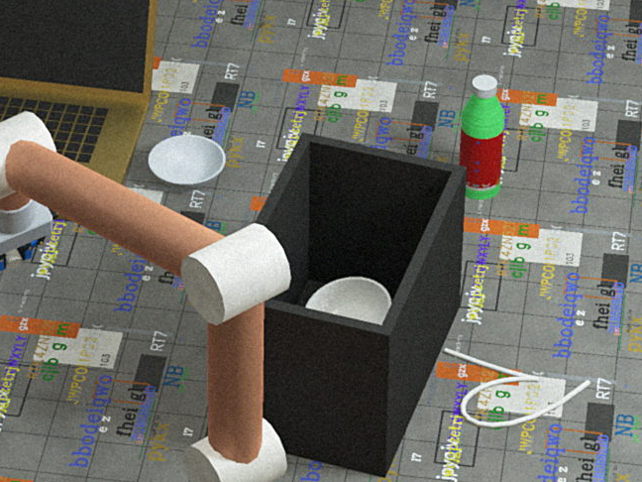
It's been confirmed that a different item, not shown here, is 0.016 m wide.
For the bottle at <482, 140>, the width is 0.05 m.
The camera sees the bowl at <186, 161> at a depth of 3.72 m.
